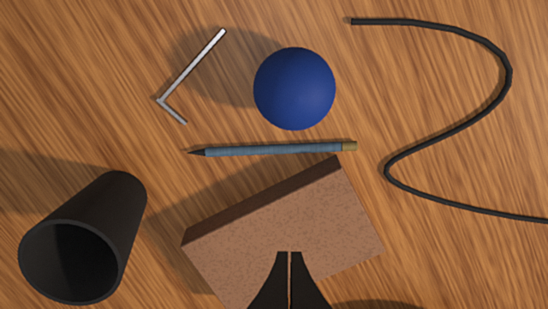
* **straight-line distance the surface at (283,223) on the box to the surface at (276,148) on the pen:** 0.058 m
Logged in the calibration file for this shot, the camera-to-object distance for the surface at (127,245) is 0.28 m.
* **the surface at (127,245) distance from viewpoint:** 0.28 m
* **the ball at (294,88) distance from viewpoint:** 0.264 m
